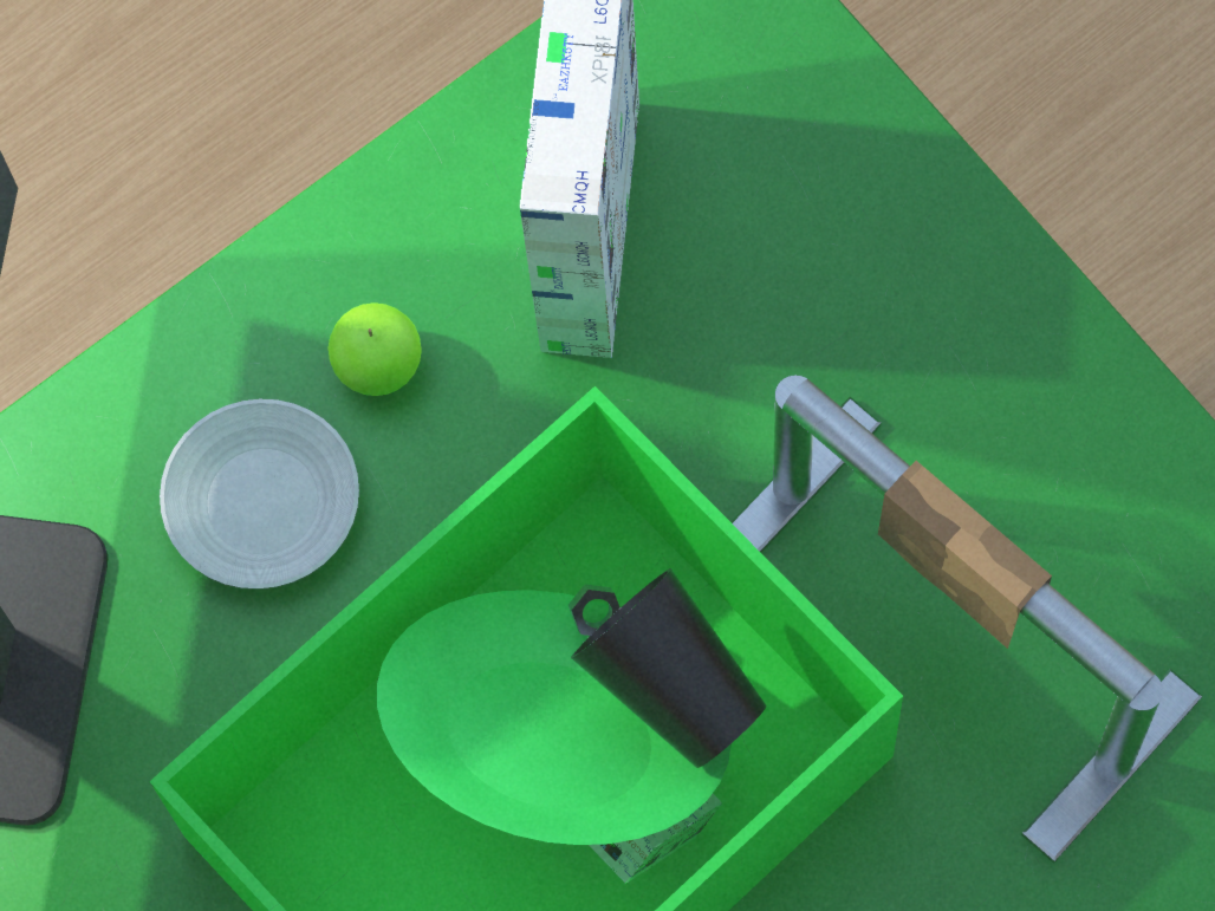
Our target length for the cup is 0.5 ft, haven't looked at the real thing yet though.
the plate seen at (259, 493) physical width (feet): 0.5
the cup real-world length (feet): 0.4
